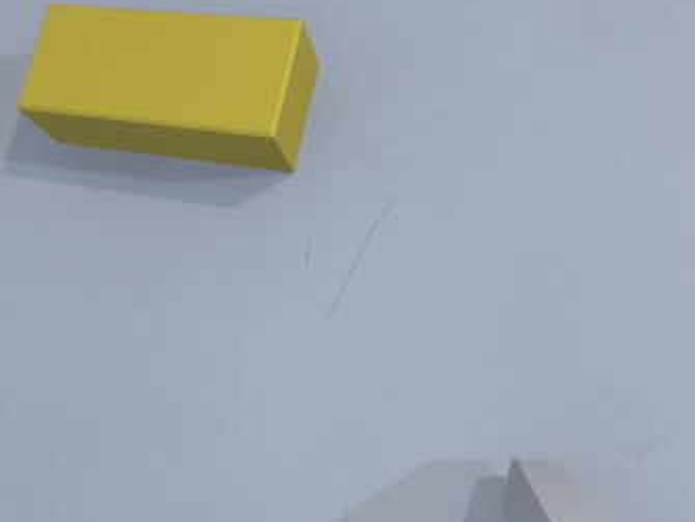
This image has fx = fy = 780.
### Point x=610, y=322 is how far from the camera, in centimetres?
14.4 centimetres

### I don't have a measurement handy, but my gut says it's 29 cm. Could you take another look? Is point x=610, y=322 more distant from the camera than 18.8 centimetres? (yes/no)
No

